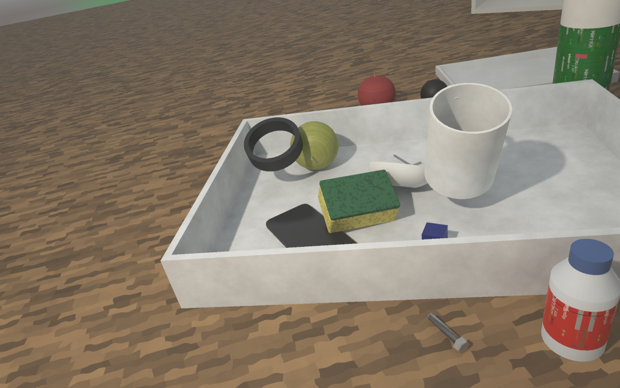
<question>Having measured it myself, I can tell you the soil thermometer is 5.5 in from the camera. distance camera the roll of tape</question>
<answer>28.7 in</answer>
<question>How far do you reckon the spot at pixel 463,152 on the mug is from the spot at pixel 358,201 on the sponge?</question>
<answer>5.7 in</answer>
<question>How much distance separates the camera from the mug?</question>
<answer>19.7 in</answer>
